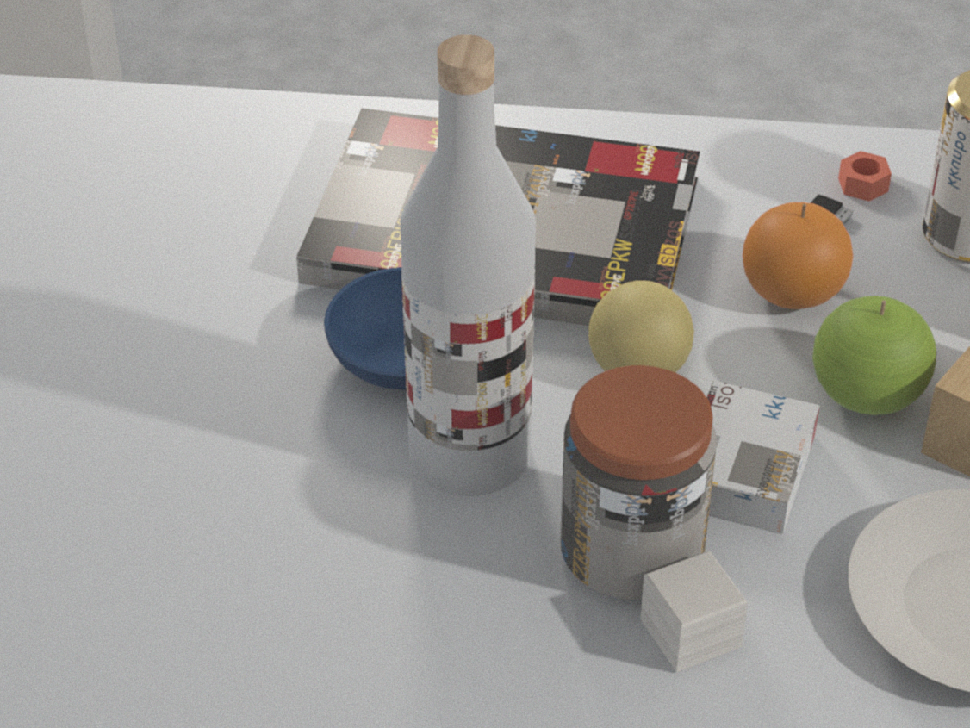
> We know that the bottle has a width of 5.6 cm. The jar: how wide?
6.2 cm wide.
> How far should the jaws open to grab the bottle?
5.6 cm wide.
